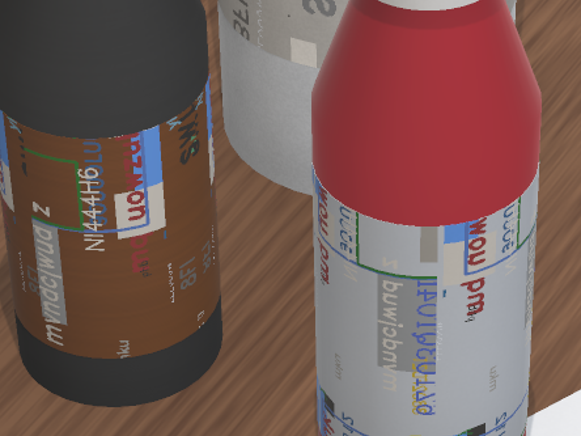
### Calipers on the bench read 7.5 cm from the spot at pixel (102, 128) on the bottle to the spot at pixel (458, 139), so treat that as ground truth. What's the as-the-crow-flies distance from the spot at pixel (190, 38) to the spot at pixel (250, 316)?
8 cm

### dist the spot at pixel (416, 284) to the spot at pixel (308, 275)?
10.1 cm

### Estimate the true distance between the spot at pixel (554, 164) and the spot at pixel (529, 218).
12.4 cm

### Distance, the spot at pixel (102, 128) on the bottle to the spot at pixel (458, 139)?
7.5 cm

